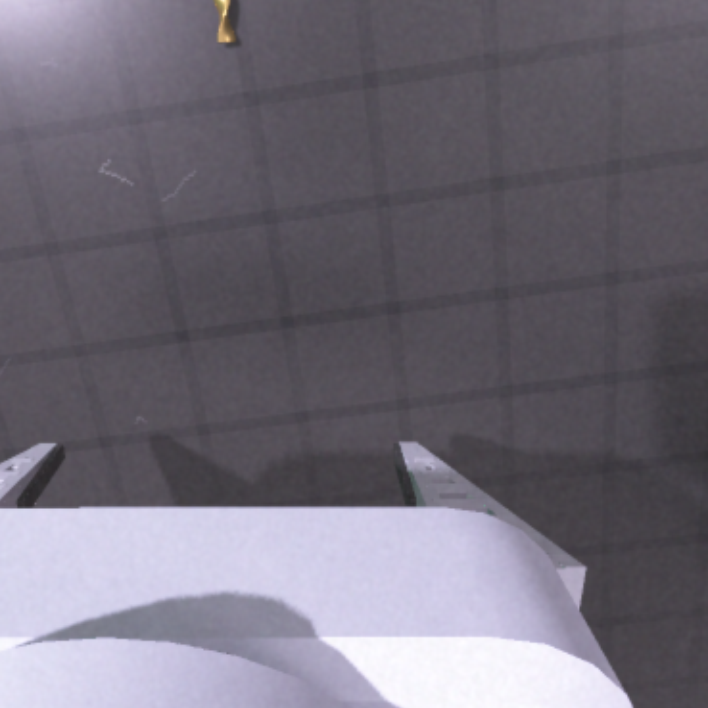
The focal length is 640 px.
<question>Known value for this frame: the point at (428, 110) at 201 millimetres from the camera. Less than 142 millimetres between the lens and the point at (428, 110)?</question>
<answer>No.</answer>
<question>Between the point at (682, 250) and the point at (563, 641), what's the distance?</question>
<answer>~175 millimetres.</answer>
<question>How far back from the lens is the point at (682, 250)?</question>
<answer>~225 millimetres.</answer>
